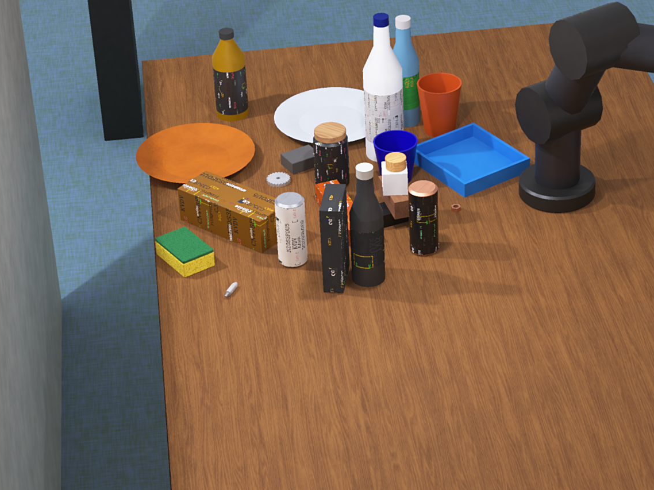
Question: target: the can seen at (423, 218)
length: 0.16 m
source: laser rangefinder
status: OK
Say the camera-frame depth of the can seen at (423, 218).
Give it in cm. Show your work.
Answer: Actual size ≈ 16.0 cm (given)
Edge pixels: (422, 180), (424, 255)
Apparent size = √((424 − 422)² + (255 − 180)²) = 75 px
Focal length ≈ 1970 px
Distance = focal length × actual size ÷ apparent size = 1970 × 16.0 ÷ 75 = 420.3 cm
